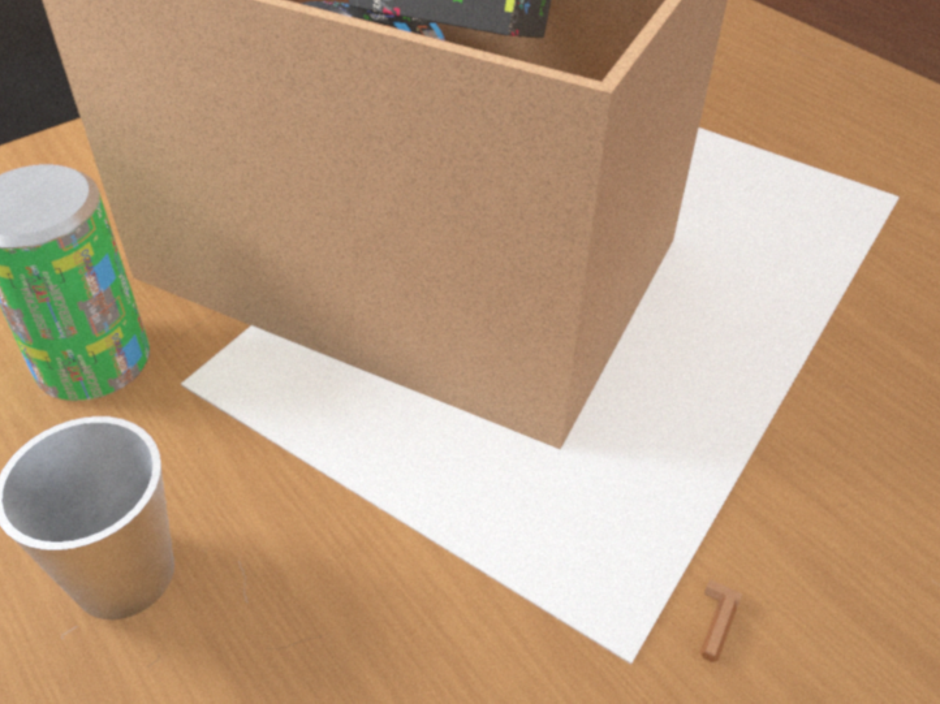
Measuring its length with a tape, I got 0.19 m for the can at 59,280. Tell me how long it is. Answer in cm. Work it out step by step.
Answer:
Actual size ≈ 19.0 cm (your figure)
No estimate is needed, so the answer is 19.0 cm.
